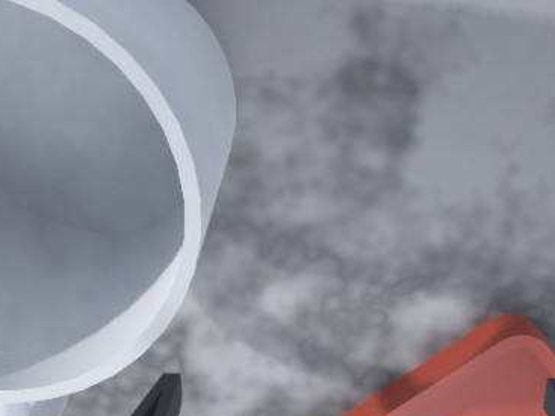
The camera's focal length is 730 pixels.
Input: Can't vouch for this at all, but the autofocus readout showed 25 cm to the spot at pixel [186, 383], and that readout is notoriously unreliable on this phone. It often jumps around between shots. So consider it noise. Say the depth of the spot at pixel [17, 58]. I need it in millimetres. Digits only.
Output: 213
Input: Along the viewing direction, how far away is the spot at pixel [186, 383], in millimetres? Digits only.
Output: 254
